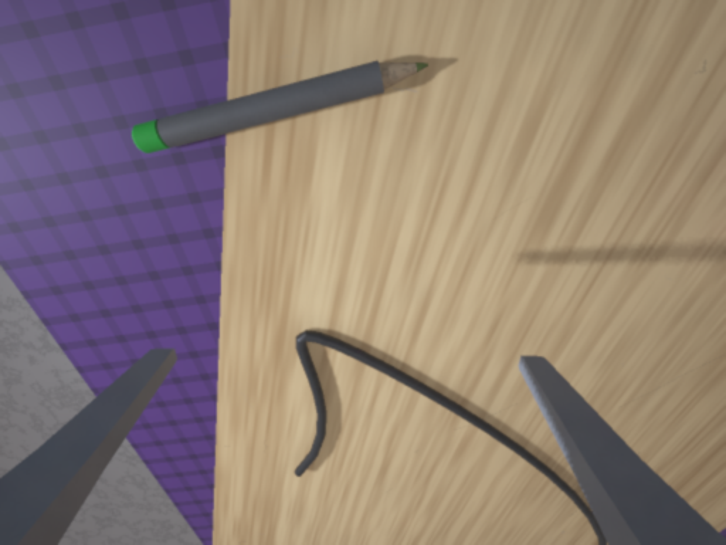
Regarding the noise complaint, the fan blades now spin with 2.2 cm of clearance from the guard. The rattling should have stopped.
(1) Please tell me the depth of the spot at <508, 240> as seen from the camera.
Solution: Around 16.1 cm
